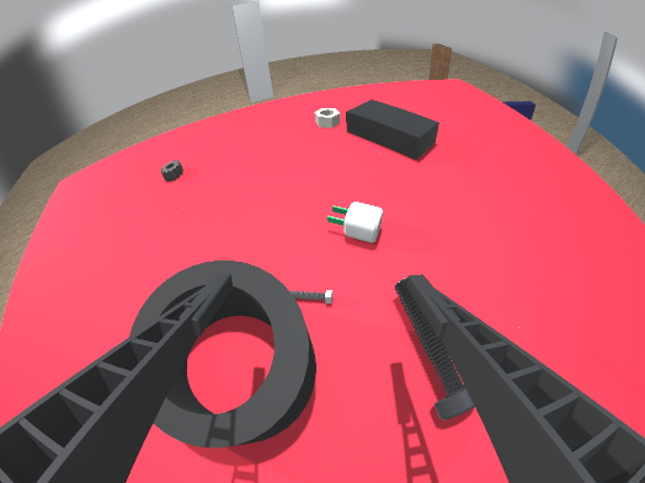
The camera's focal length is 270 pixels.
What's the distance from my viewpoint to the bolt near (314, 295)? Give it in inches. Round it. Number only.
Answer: 7
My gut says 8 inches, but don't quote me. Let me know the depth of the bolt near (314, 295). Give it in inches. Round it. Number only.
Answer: 7
